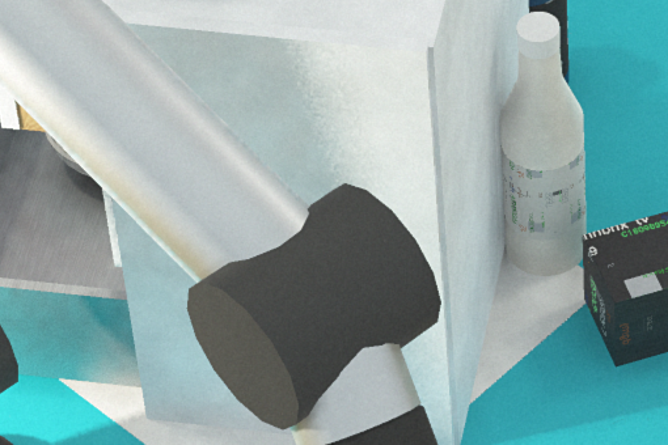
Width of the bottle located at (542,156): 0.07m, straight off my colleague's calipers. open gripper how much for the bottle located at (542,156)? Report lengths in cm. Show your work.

True size ≈ 7.0 cm (as stated)
There's nothing to calculate: the width is 7.0 cm.
